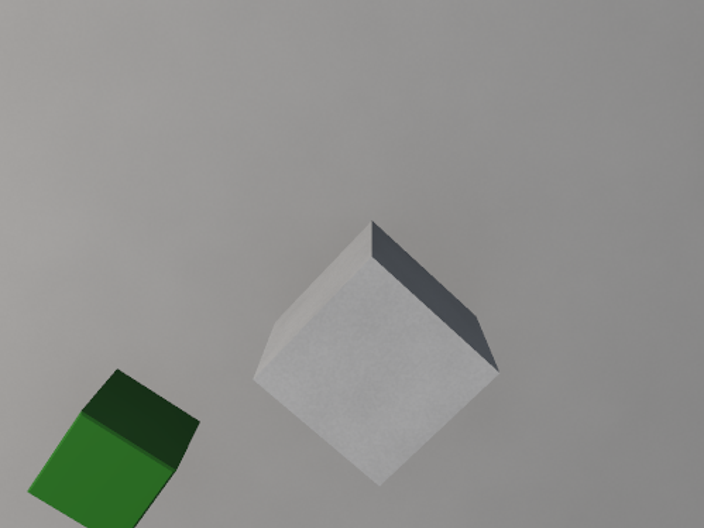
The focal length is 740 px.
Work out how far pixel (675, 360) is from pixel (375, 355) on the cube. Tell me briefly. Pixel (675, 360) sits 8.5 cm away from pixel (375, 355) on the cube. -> I'll go with the given 8.5 cm.
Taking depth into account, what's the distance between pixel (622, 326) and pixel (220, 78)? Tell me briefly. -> 11.5 cm
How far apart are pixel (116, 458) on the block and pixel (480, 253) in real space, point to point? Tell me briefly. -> It comes to 9.8 cm.
